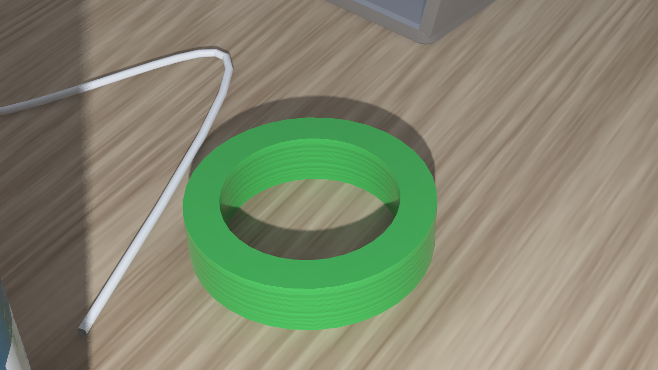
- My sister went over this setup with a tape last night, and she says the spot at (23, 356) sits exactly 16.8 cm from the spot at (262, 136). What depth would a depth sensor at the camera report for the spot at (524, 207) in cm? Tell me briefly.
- It's 36.9 cm away.
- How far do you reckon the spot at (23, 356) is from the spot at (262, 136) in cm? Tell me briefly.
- From what you told me, 16.8 cm.
